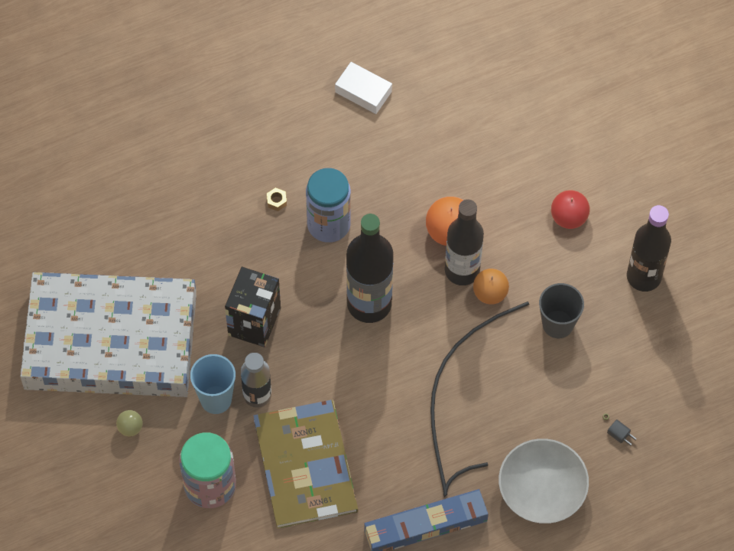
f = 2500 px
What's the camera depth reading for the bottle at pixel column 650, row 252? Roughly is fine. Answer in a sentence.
It's 4.1 meters away.

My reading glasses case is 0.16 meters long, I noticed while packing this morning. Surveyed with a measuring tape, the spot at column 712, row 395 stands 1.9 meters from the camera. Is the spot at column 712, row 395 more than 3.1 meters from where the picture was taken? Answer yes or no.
No

